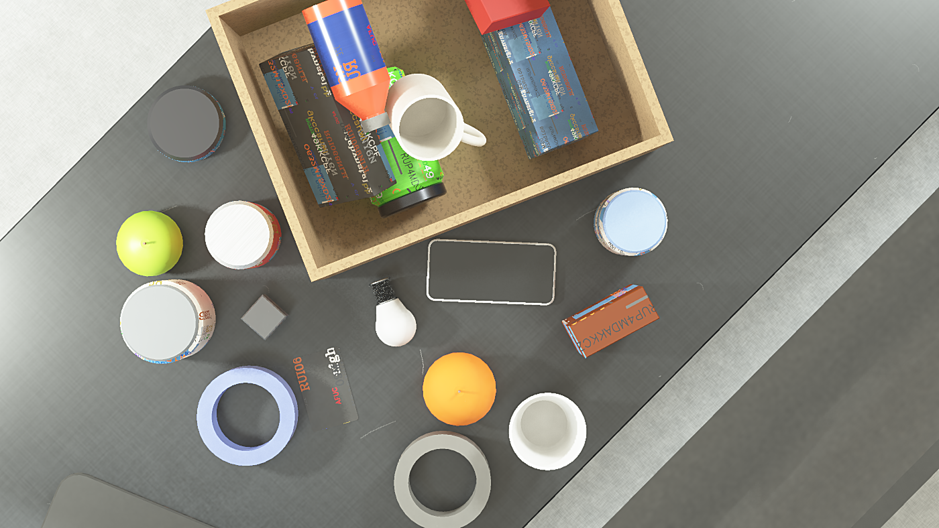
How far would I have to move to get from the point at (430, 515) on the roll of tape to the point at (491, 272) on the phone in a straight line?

0.28 m

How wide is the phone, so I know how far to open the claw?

0.07 m

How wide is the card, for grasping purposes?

0.05 m

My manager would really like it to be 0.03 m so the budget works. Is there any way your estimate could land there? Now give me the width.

0.05 m

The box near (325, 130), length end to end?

0.18 m

